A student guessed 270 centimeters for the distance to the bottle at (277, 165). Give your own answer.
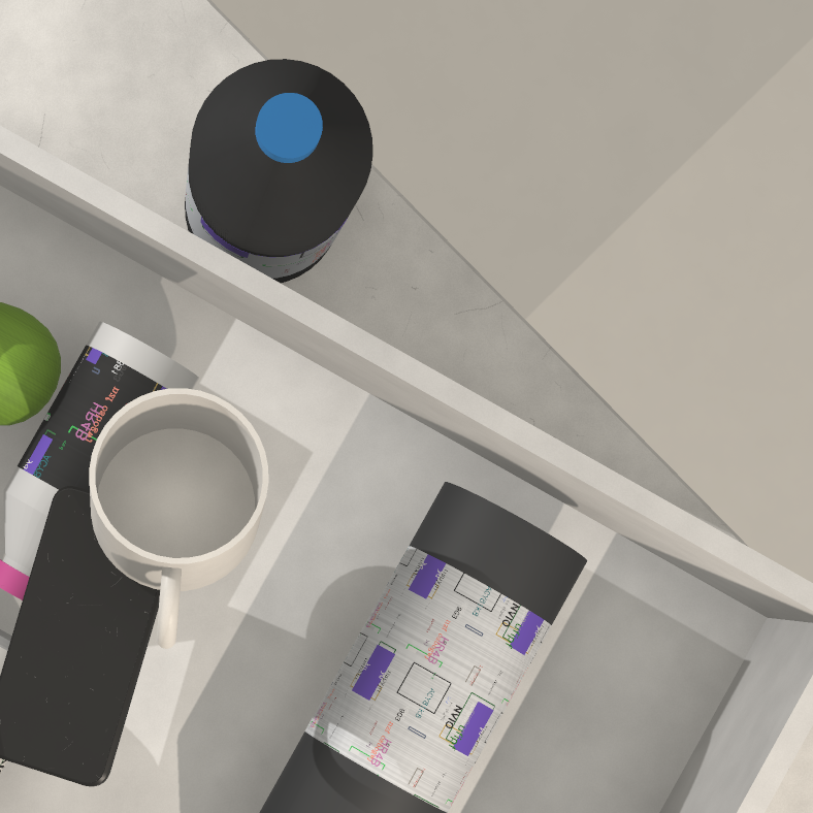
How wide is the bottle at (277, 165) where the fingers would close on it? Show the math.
Distance from the camera ≈ 136.1 cm
Edge pixels: (196, 116), (354, 205)
Size in the image = √((354 − 196)² + (205 − 116)²) = 181 px
Focal length ≈ 2850 px
Physical size = distance from the camera × size in the image ÷ focal length = 136.1 × 181 ÷ 2850 = 8.6 cm
